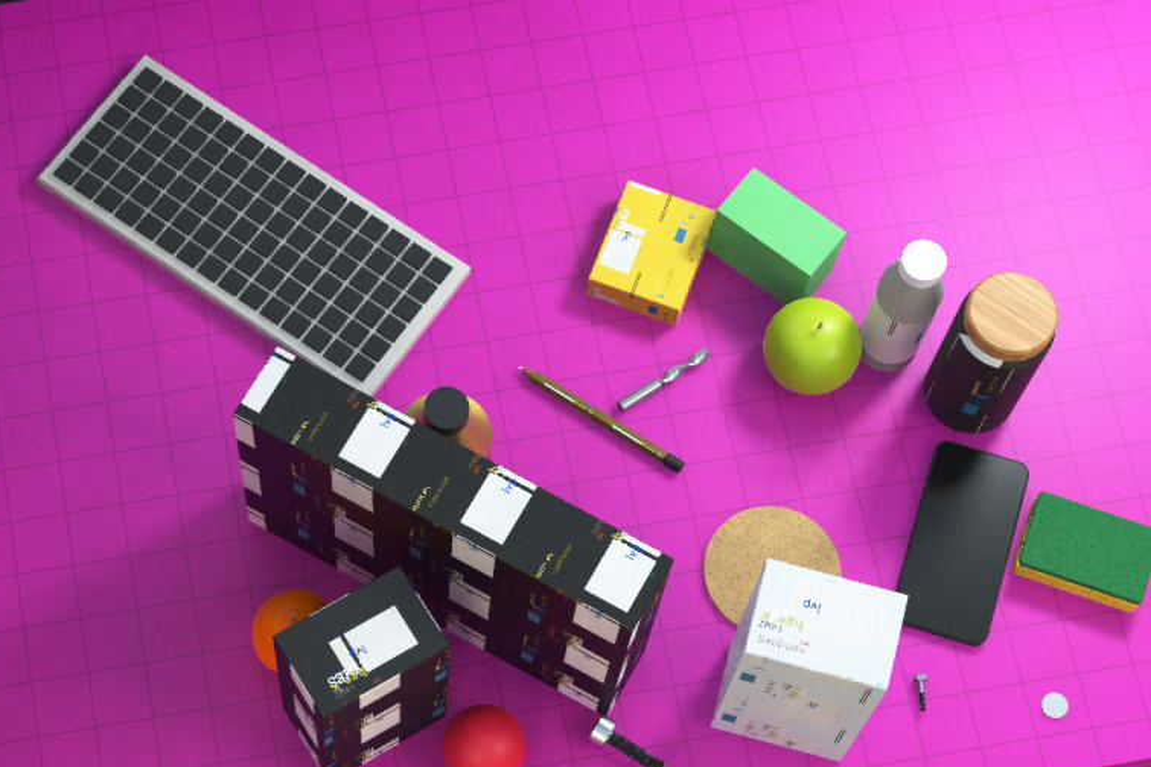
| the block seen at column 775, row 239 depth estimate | 5.9 feet |
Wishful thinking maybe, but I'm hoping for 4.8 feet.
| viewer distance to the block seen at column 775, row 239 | 5.9 feet |
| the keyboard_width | 0.4 feet |
